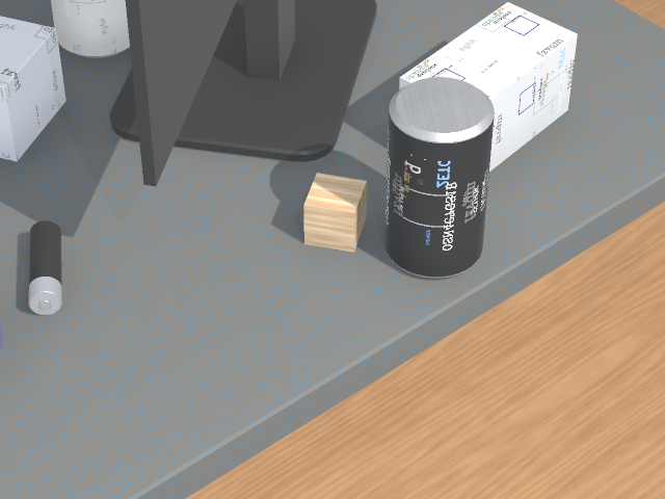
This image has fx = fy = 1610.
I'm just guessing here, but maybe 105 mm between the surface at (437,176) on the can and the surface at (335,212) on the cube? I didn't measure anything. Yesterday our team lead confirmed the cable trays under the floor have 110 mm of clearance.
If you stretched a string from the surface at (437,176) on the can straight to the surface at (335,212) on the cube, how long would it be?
Around 93 mm.

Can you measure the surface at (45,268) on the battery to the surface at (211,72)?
Roughly 250 mm.

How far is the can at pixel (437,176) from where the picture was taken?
I'd say 1005 mm.

